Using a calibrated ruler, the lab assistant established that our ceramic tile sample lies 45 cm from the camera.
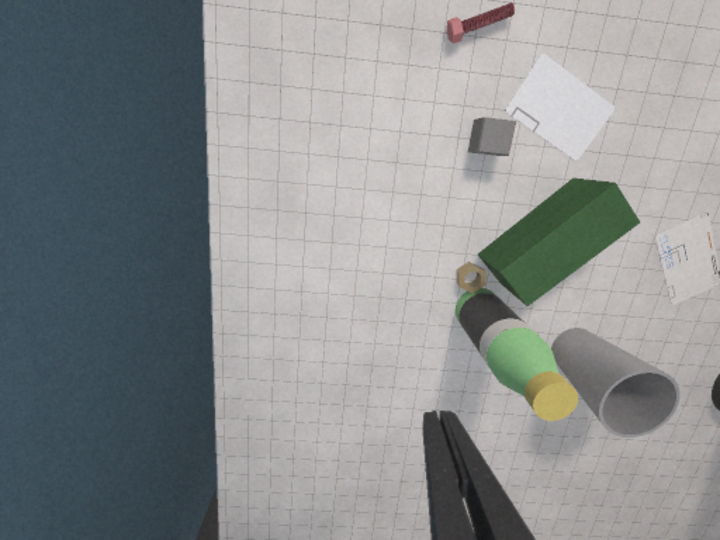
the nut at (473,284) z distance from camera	36.9 cm
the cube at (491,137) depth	30.7 cm
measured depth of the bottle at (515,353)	27 cm
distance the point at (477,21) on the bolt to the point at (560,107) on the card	10.6 cm
